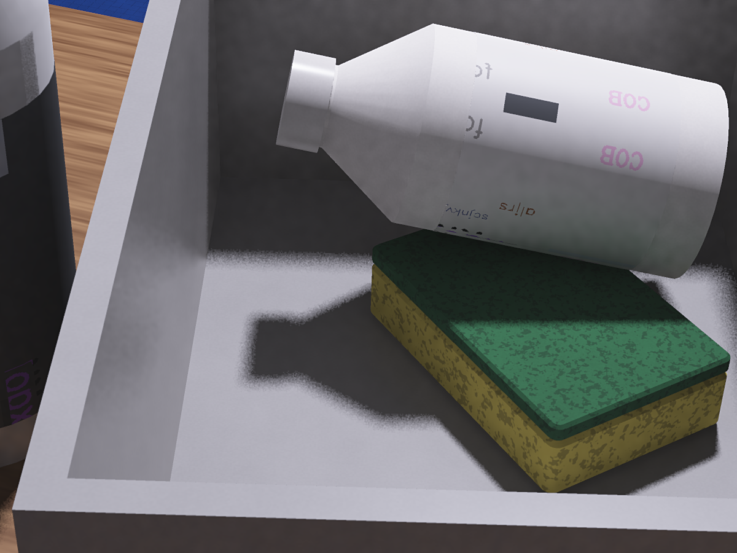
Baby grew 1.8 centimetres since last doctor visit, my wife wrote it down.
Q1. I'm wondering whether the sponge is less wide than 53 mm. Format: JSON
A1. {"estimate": false}

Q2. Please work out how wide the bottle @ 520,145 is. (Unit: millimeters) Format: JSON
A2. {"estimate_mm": 62}

